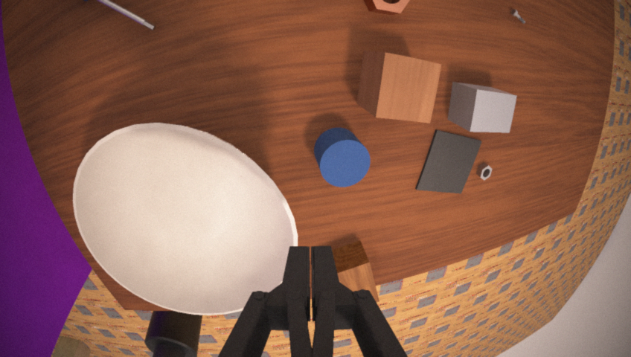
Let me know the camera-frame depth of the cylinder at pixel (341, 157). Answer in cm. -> 19.2 centimetres
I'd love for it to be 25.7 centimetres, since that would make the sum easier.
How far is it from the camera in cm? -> 19.2 centimetres
